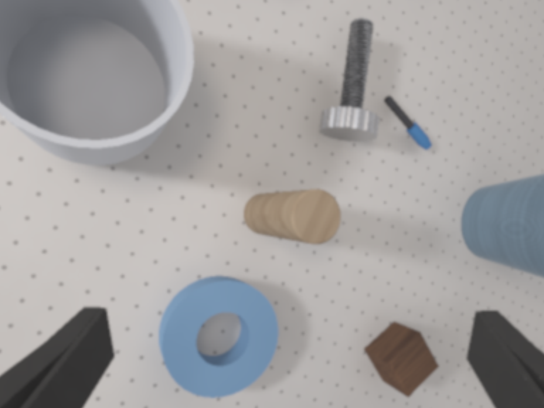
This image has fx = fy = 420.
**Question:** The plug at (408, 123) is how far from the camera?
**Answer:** 306 mm.

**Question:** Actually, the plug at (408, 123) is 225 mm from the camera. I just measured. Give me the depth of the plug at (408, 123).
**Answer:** 225 mm.

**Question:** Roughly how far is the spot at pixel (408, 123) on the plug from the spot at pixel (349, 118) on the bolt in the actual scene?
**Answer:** 55 mm.

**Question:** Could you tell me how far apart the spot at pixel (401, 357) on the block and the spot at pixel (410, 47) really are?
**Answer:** 168 mm.

